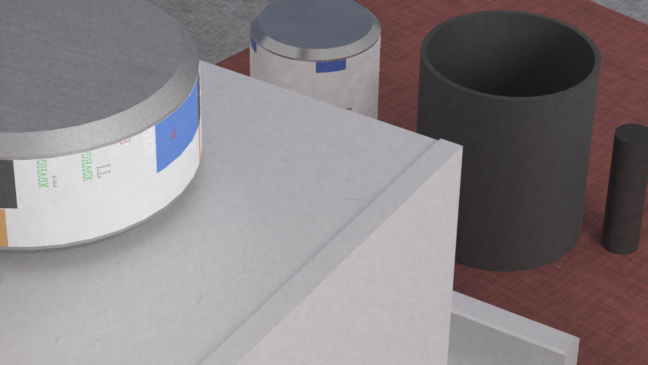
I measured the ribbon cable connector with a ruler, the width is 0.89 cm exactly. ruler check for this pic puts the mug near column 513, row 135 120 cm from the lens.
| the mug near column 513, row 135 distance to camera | 120 cm |
